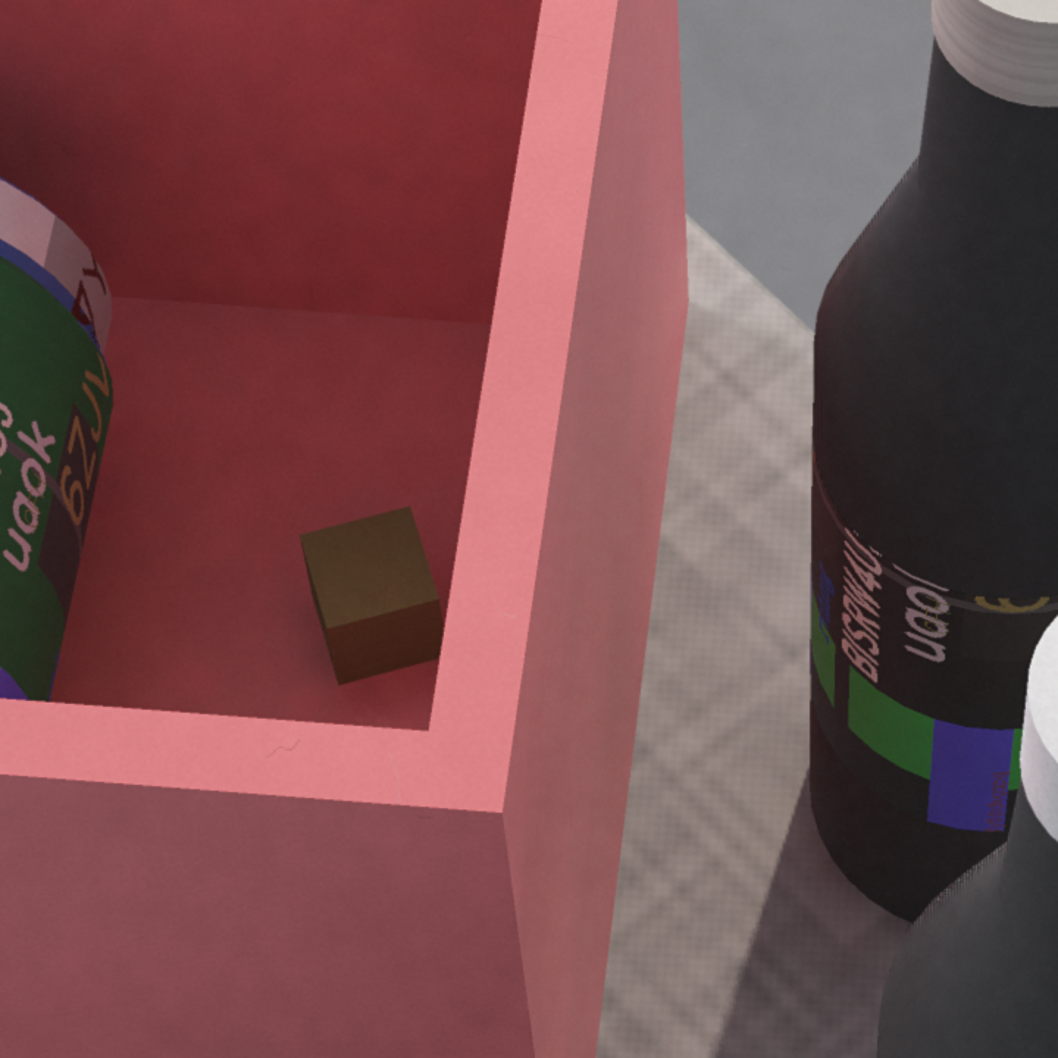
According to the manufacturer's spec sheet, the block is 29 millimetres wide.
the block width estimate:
29 millimetres.
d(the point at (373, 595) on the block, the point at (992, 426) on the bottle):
237 millimetres.
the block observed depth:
944 millimetres.
